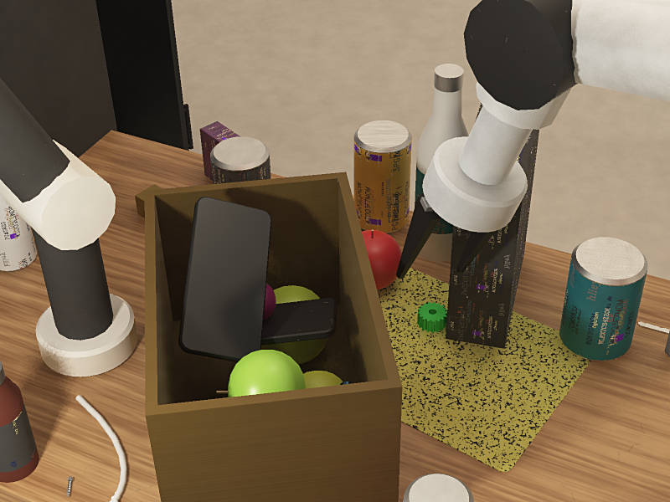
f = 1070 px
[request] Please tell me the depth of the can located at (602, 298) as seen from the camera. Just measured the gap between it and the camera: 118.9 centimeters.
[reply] 118.9 centimeters
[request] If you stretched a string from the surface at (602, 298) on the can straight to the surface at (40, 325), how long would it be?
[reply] ~64.7 centimeters
